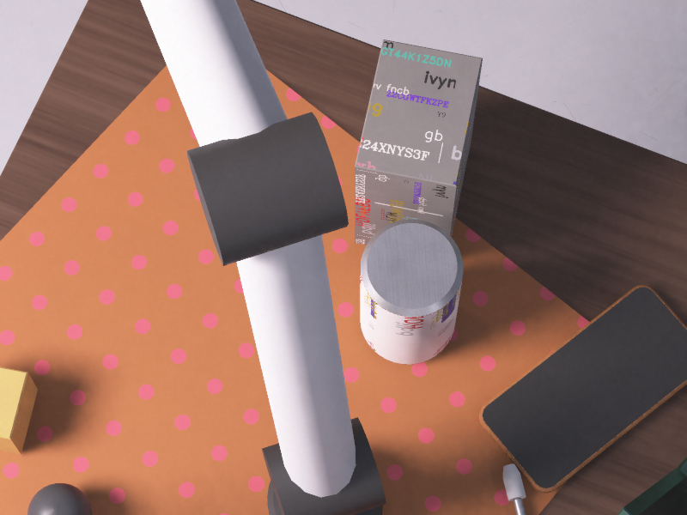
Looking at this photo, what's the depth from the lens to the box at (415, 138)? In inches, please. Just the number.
52.2

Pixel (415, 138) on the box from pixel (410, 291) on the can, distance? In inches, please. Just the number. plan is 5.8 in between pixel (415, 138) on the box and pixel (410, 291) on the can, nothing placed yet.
3.8

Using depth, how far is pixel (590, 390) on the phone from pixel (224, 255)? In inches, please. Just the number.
19.5

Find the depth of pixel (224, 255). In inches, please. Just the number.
38.9

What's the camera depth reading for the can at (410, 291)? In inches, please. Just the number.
52.2

